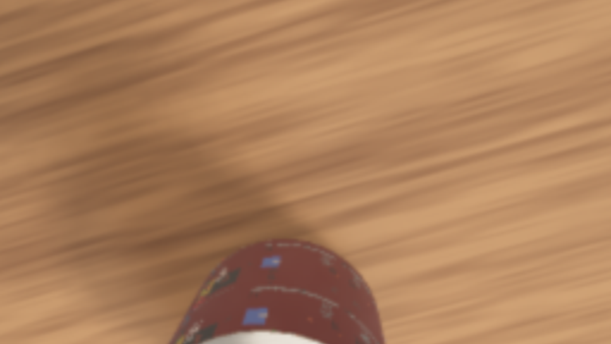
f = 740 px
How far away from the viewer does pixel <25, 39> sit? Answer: ~10.8 inches
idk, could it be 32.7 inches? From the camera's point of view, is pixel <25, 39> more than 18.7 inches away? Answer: no
